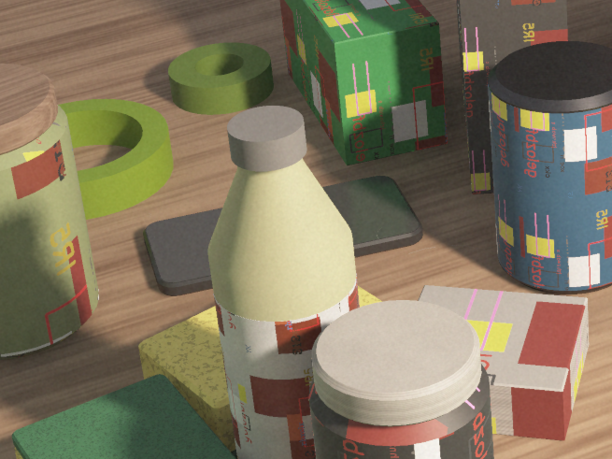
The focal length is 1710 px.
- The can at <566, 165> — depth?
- roughly 82.2 centimetres
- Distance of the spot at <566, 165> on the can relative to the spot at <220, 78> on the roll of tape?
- roughly 31.6 centimetres
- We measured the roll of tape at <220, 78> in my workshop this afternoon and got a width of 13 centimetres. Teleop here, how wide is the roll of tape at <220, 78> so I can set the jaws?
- 13 centimetres
